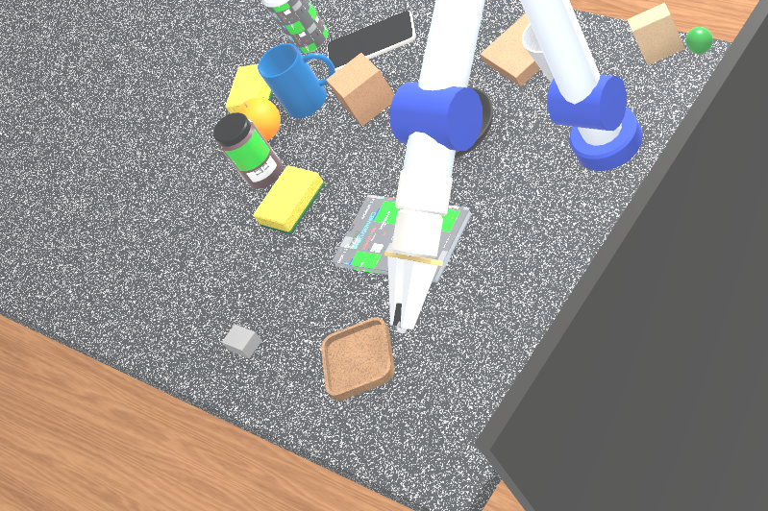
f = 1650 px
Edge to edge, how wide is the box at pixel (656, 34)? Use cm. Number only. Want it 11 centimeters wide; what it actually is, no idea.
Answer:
6
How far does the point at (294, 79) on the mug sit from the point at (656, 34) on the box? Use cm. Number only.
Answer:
59
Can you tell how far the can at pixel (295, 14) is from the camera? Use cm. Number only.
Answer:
268
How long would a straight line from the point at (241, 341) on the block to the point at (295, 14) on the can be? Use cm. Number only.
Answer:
60
